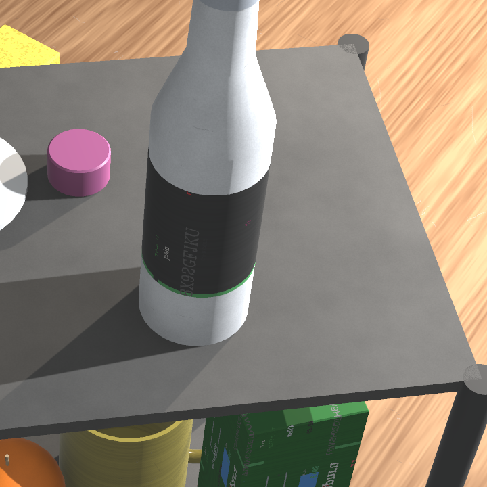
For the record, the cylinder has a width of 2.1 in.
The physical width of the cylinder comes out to 2.1 in.
